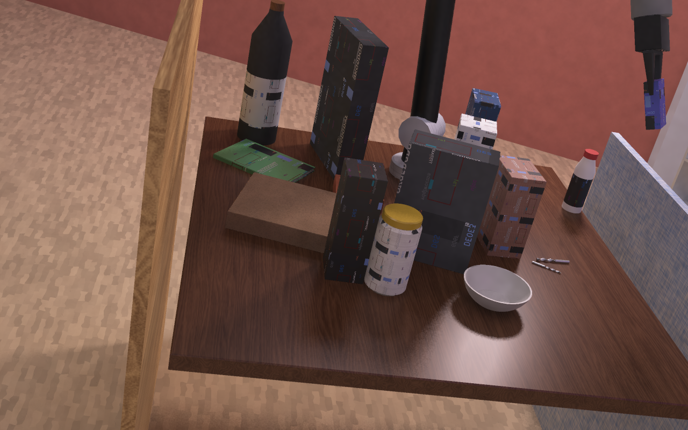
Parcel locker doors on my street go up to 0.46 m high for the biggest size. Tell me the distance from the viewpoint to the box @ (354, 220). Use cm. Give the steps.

Actual size ≈ 21.1 cm
Opposite edges: (342, 281), (368, 160)
Size in pixels = √((368 - 342)² + (281 - 160)²) = 124 px
Focal length ≈ 840 px
Distance from the camera = focal length × actual size / size in pixels = 840 × 21.1 / 124 = 142.9 cm
